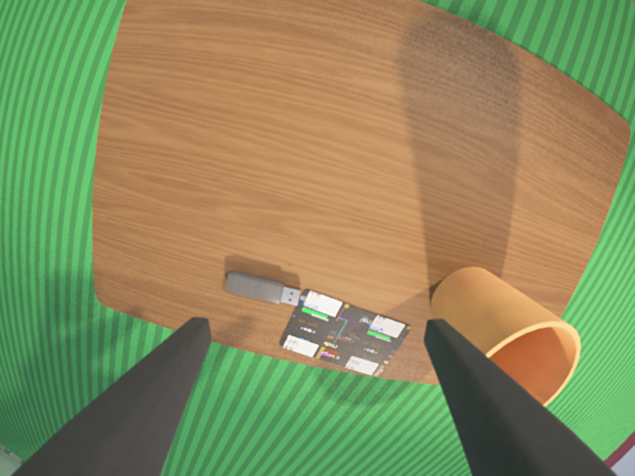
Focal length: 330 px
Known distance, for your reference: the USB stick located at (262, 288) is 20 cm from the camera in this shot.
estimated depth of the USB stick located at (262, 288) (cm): 20
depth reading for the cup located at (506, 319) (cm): 13.1
